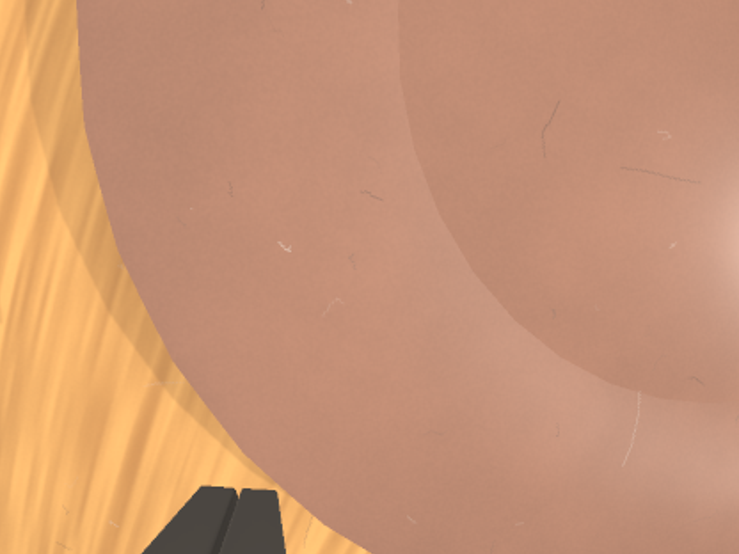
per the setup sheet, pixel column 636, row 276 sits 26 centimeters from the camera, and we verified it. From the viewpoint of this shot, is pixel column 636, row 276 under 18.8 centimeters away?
No
